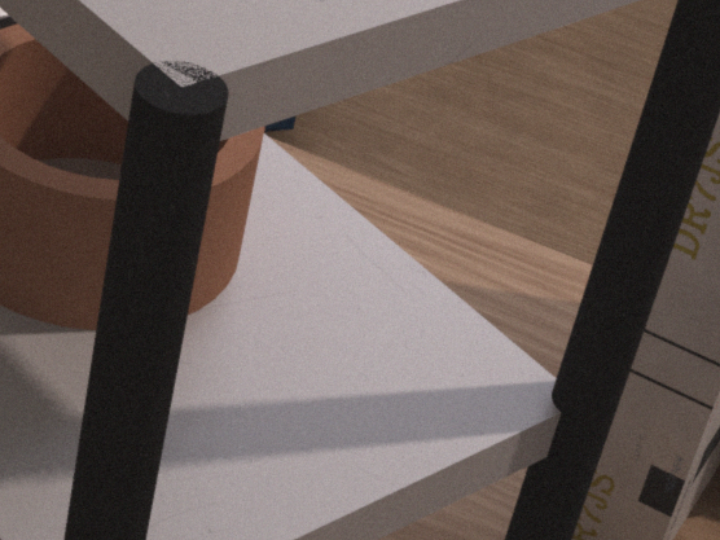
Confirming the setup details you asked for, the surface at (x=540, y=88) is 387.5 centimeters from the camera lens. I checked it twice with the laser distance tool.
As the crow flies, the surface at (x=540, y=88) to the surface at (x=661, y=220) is 307.8 centimeters.
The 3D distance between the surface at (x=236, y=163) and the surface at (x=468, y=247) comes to 52.9 centimeters.
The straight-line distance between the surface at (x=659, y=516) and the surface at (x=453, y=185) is 246.1 centimeters.
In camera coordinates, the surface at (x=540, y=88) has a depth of 387.5 centimeters.
